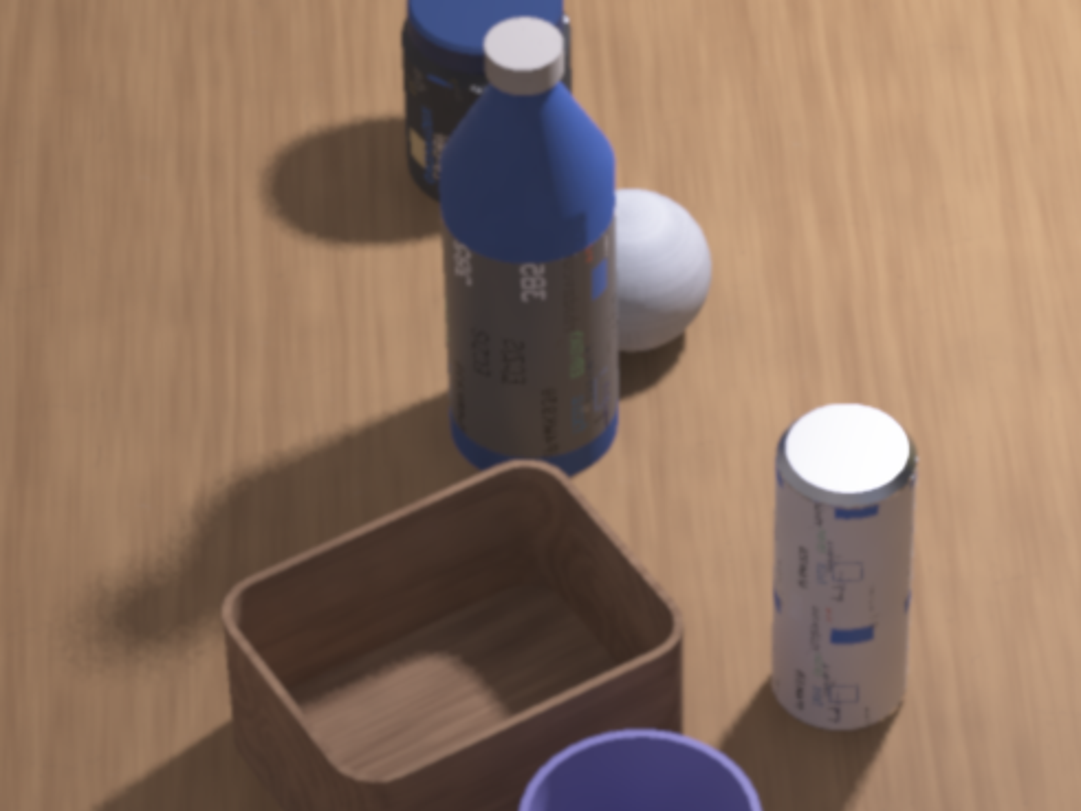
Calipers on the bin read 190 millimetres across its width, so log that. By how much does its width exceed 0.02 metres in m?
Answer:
0.17
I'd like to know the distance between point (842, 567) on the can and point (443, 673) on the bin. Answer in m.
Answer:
0.2
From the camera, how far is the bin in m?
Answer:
2.33
